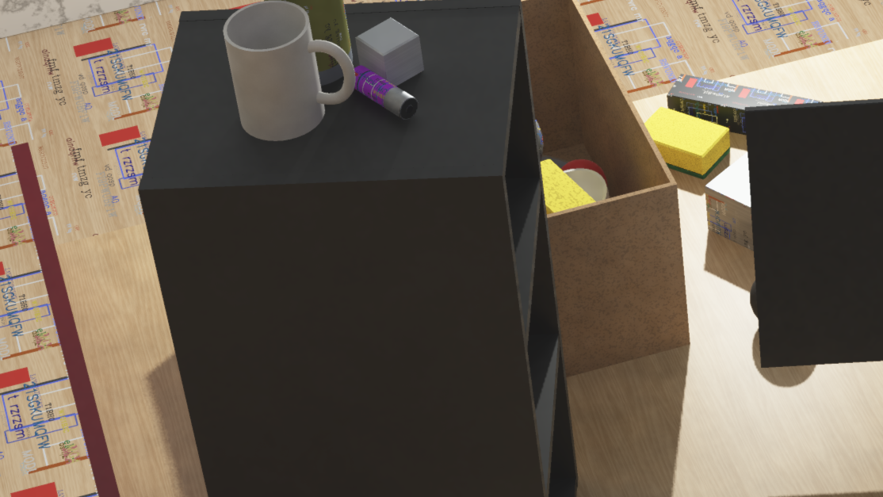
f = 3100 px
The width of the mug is 0.1 m.
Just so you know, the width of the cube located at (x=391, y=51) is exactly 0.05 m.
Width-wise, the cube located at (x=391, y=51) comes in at 0.05 m.
